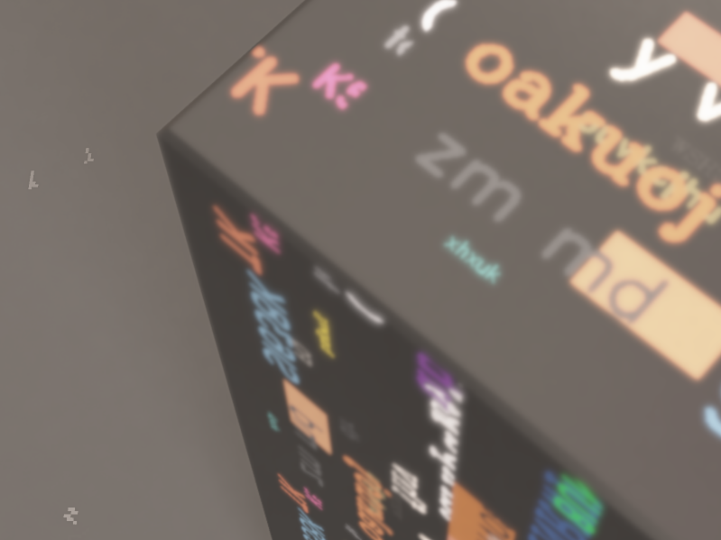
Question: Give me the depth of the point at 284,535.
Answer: It's 23 cm away.

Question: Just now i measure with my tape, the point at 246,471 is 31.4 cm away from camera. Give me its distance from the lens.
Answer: 31.4 cm.

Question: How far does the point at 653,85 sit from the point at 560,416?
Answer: 3.1 cm

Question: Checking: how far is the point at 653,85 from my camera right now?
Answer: 12.5 cm.

